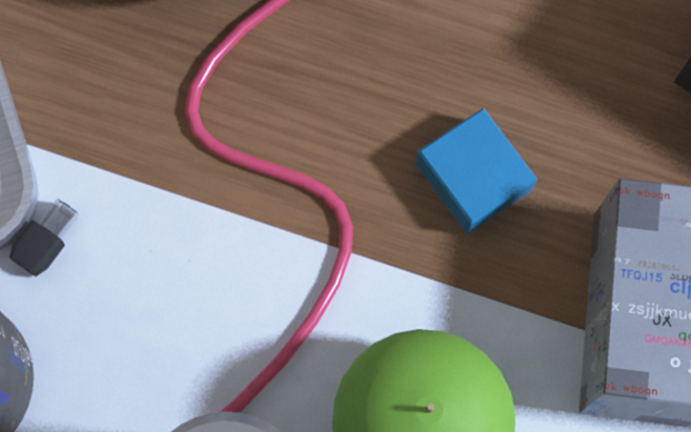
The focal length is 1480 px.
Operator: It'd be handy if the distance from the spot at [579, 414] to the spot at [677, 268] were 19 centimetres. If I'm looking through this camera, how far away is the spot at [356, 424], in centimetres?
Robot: Approximately 61.7 centimetres.
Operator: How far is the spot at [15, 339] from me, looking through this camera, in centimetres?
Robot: Depth: 64.6 centimetres.
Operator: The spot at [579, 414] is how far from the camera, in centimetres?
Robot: Depth: 68.2 centimetres.
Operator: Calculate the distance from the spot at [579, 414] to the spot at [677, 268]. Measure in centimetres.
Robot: That's roughly 9 centimetres.
